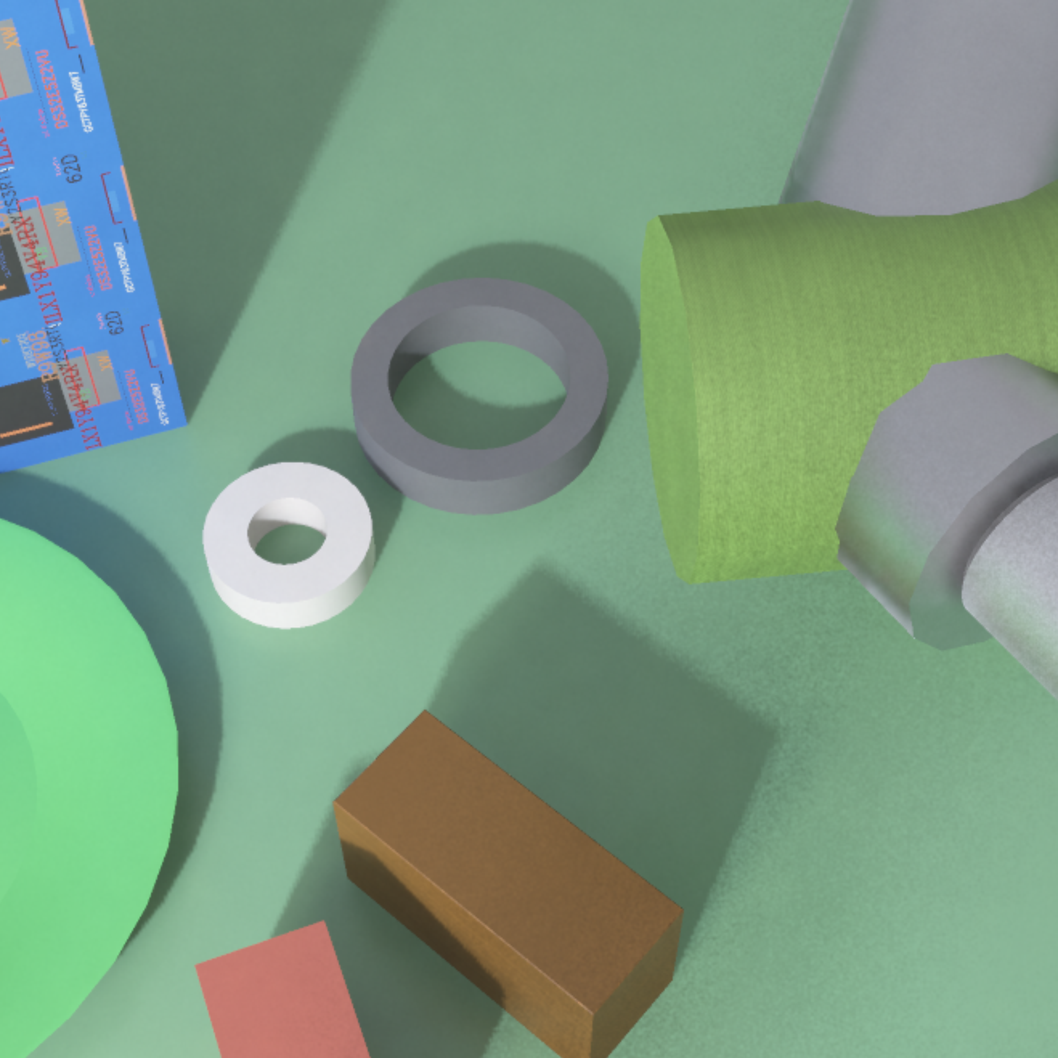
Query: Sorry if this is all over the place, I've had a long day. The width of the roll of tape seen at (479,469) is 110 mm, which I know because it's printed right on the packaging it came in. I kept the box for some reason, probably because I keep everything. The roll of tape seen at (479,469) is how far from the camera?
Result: 815 mm
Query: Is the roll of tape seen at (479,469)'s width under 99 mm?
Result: no
